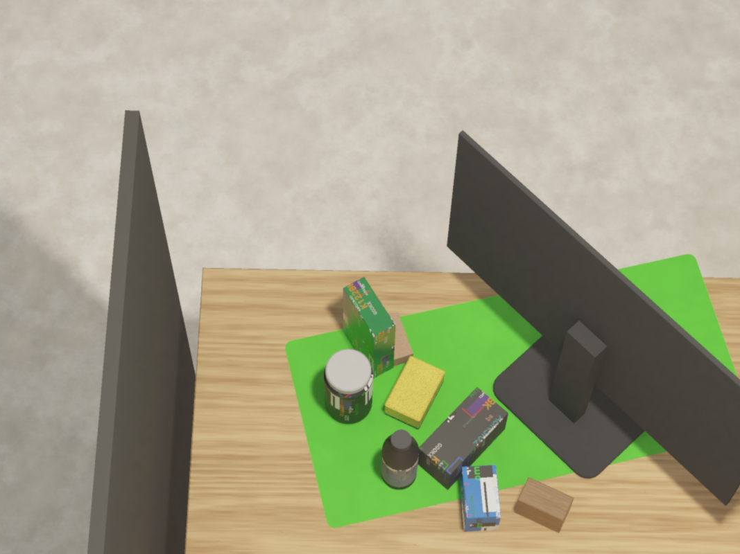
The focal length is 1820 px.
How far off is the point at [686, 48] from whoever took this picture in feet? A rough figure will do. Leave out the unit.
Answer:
13
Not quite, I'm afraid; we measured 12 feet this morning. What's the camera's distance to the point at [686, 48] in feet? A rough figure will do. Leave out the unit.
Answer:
12
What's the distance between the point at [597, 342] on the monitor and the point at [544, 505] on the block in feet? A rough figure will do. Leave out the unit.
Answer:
1
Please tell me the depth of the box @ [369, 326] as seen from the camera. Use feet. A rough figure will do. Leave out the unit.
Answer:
8
